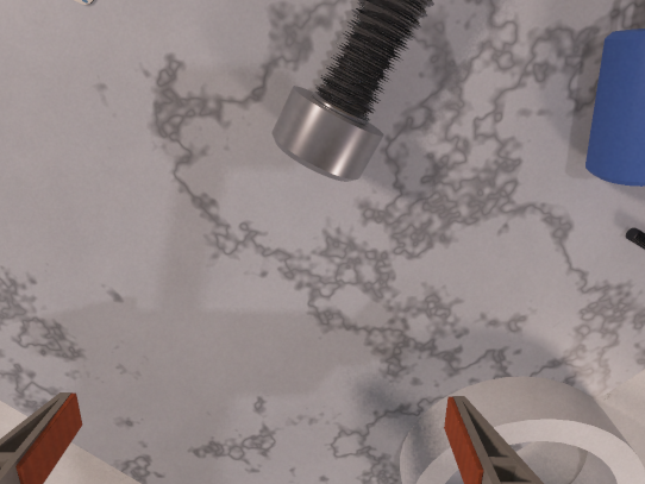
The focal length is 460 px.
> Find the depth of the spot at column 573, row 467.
0.223 m.
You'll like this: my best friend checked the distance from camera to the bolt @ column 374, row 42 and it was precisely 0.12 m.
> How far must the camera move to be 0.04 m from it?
0.08 m.
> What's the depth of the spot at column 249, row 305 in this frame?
0.178 m.
